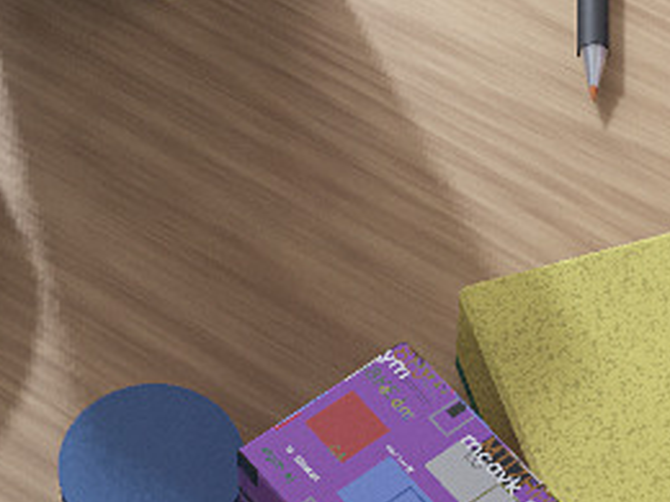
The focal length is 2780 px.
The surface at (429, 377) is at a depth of 76 cm.
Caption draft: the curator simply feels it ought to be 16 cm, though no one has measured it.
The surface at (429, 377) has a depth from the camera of 76 cm.
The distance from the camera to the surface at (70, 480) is 80.3 cm.
